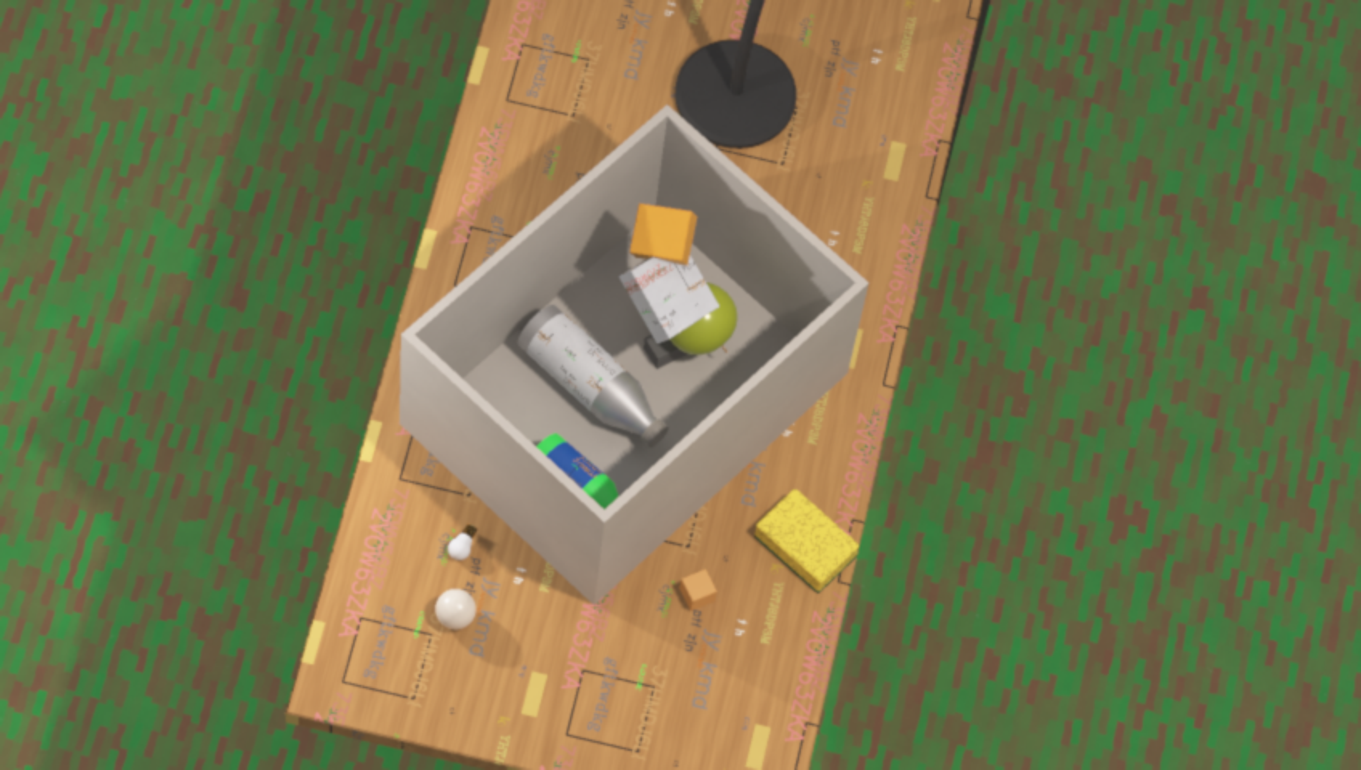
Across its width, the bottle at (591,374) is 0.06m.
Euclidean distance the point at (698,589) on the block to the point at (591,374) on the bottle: 0.28m.
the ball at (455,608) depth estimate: 4.72m.
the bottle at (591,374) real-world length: 0.2m.
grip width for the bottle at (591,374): 0.06m.
